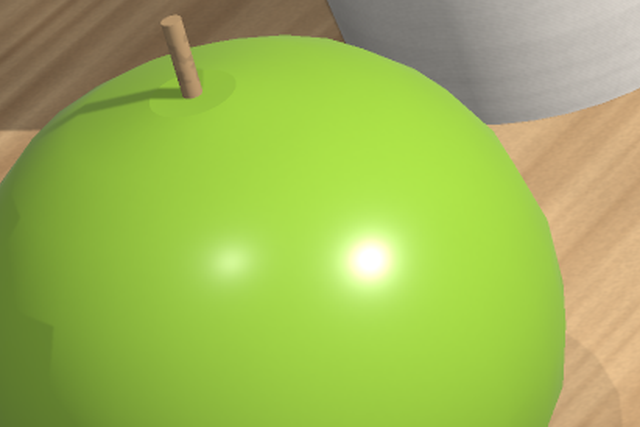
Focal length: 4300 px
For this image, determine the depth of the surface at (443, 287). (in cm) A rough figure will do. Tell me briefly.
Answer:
50 centimetres, roughly.
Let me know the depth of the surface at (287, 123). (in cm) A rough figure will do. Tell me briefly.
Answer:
Approximately 51 centimetres.
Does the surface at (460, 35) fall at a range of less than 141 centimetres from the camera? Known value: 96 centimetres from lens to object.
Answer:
yes
